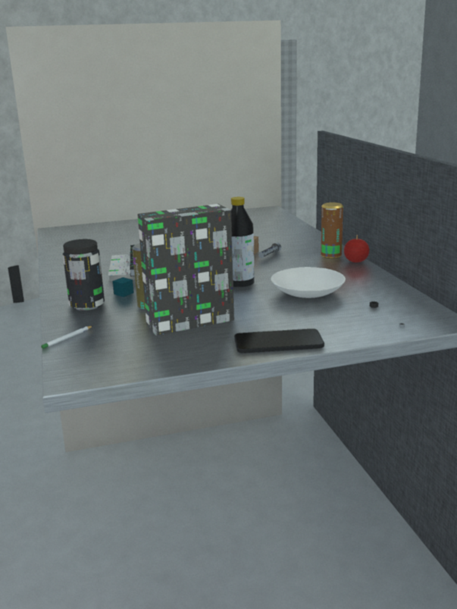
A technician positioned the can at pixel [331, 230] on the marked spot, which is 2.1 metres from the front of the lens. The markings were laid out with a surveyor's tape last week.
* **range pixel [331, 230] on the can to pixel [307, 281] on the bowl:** 0.3 metres
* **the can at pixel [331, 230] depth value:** 2.1 metres
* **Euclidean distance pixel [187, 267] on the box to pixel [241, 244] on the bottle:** 0.3 metres
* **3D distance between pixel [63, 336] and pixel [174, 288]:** 0.3 metres
